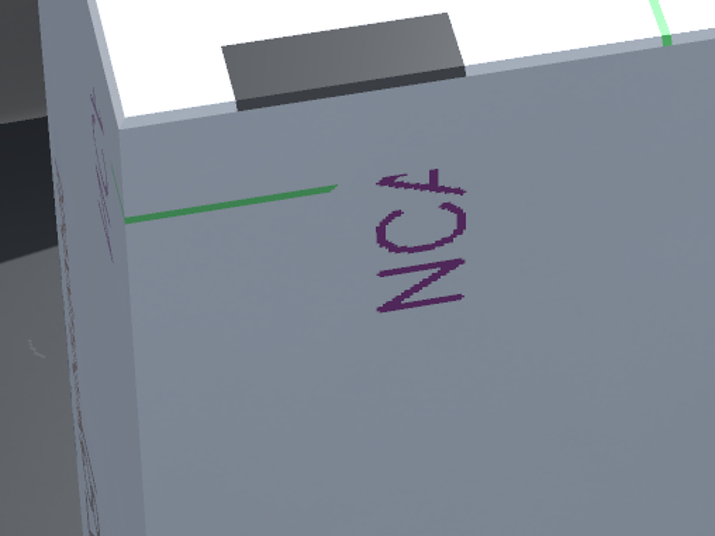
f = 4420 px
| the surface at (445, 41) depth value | 44.9 centimetres |
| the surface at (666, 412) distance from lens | 49.2 centimetres |
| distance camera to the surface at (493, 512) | 49.9 centimetres |
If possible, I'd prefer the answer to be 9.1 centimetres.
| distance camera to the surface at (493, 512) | 49.9 centimetres |
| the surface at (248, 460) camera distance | 48.3 centimetres |
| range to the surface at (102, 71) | 45 centimetres |
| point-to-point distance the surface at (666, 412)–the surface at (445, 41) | 6.4 centimetres |
